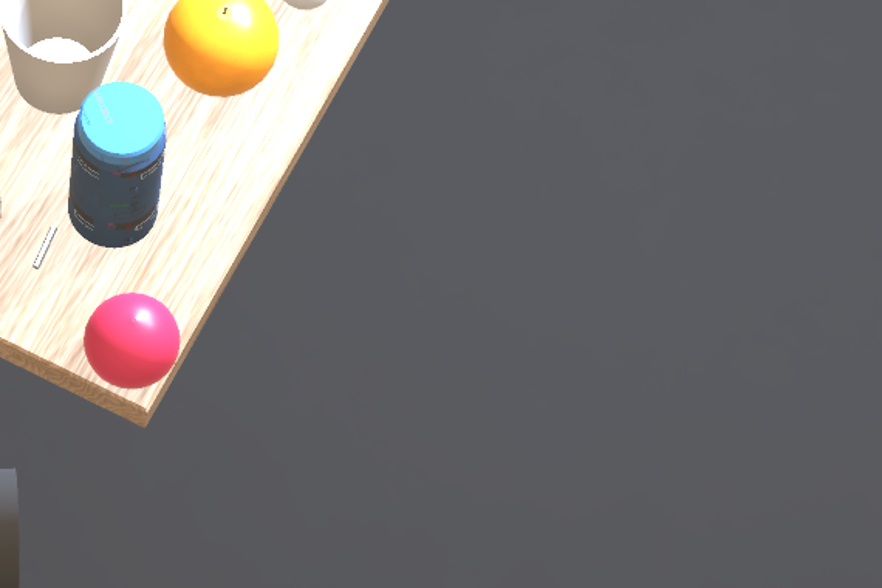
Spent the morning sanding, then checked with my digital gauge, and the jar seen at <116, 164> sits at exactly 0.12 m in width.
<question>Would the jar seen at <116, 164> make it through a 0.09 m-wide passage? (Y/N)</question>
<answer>N</answer>
